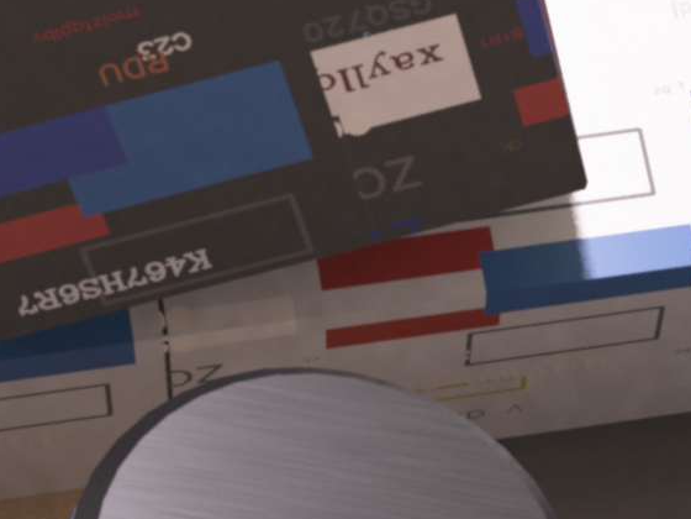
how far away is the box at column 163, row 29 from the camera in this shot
The depth is 64cm.
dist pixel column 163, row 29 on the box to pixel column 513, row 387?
It's about 14.9cm.
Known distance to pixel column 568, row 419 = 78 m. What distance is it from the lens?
78 m can't be right. It looks like about 77.8cm.
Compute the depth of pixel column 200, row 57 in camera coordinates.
64.5cm, roughly.
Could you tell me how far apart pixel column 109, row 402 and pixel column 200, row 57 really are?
It comes to 11.1cm.
